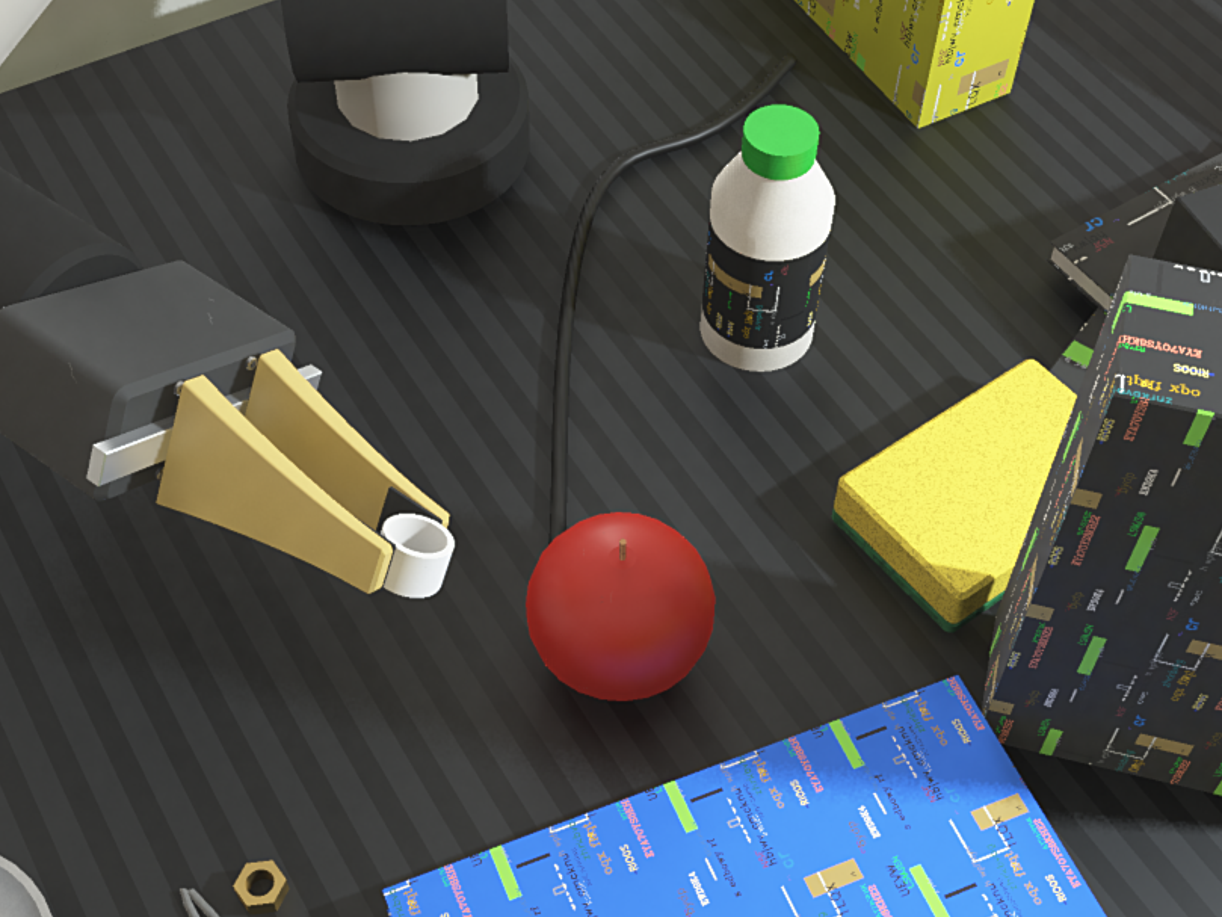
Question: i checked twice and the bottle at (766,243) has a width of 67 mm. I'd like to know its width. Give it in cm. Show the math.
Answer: Actual span = 6.7 cm (as stated)
There's nothing to calculate: the width is 6.7 cm.
